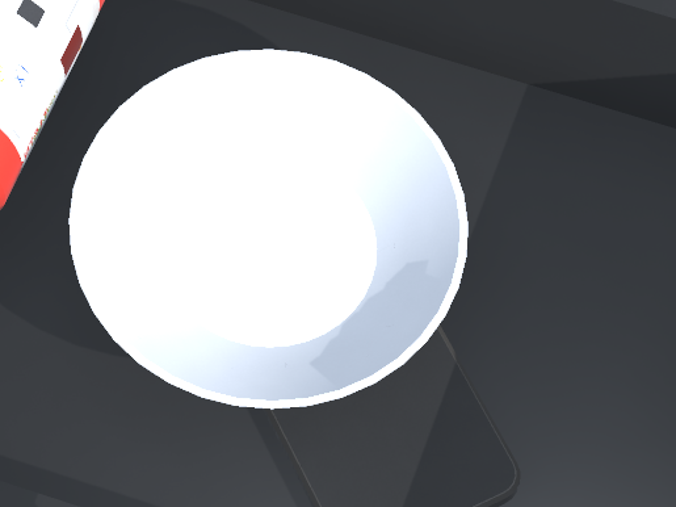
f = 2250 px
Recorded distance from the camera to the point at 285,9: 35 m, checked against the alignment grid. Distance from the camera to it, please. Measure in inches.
It looks closer to 35.3 inches, so I'd double-check that 35 m.

